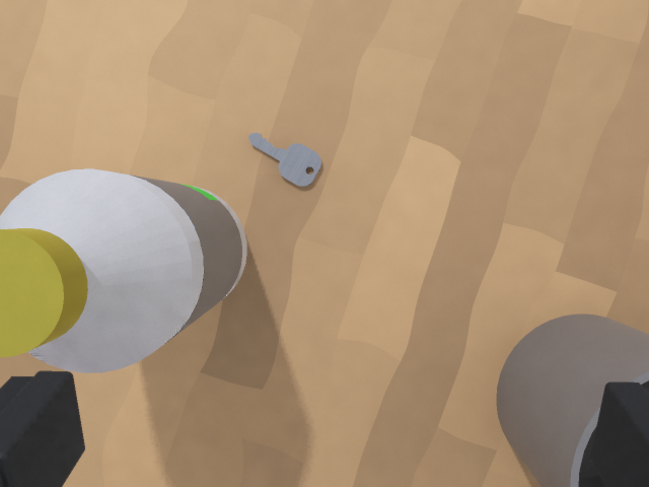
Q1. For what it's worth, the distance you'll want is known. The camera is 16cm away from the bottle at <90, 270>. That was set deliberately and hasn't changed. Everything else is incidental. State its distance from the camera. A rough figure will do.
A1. 16cm.

